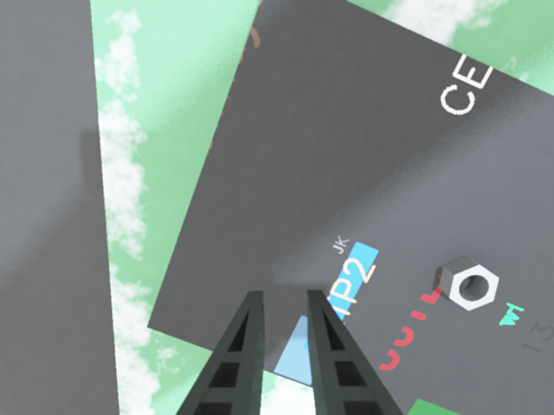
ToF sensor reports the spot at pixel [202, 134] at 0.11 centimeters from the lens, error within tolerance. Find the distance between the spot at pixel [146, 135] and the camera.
~12.5 centimeters

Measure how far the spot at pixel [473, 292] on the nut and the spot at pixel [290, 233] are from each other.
~7.4 centimeters

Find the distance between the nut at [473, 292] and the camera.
~11.9 centimeters

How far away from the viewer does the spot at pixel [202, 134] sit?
That 0.11 centimeters doesn't fit this picture. I'd estimate 12.4 centimeters.

